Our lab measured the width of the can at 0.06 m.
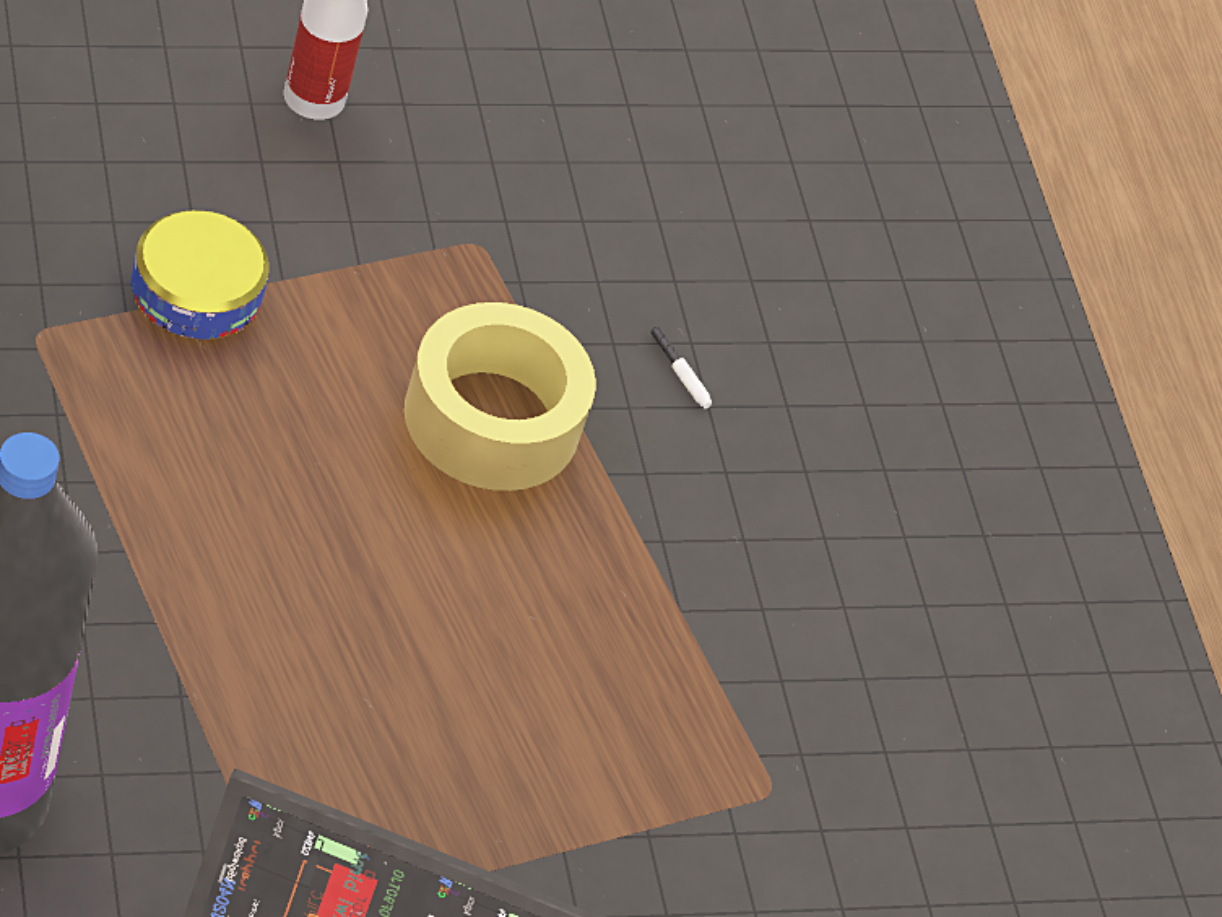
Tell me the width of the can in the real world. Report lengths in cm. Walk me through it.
Actual size = 6.0 cm (given)
No estimate is needed, so the answer is 6.0 cm.
